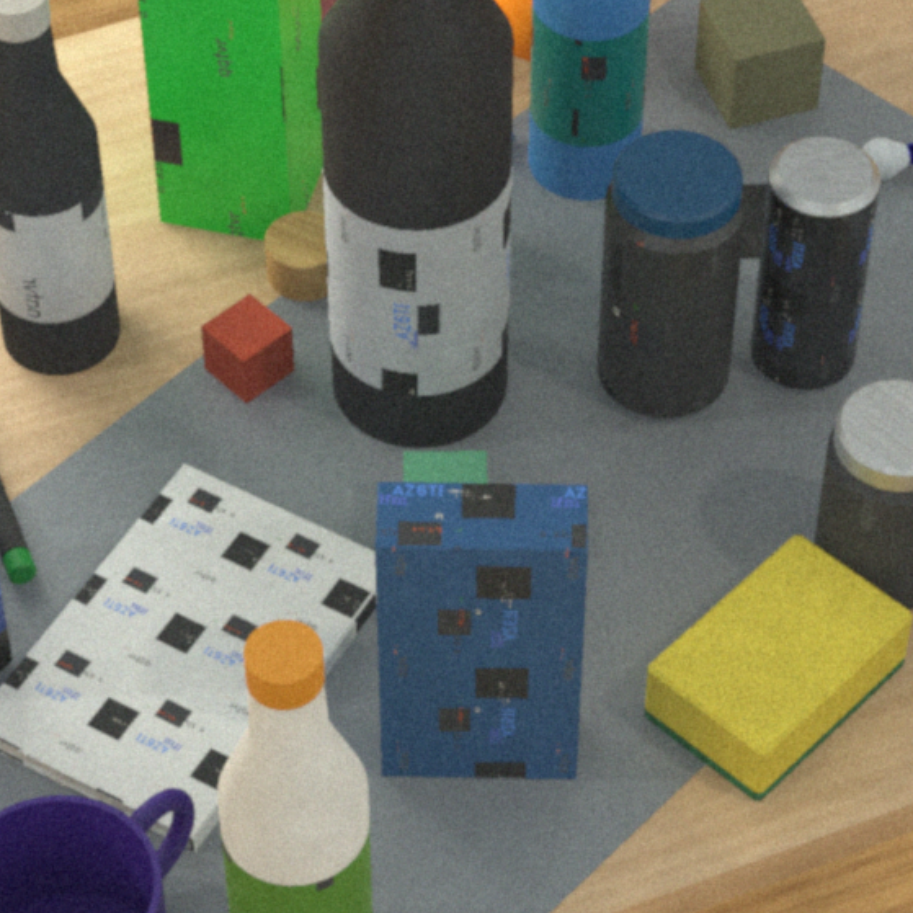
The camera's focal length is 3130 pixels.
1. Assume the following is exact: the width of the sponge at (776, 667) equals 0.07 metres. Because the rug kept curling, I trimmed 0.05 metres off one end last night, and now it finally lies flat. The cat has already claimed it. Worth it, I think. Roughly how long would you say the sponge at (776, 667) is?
0.1 metres.
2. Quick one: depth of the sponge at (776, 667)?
1.28 metres.
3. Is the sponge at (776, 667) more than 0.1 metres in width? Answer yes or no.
No.
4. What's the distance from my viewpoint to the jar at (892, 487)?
1.27 metres.
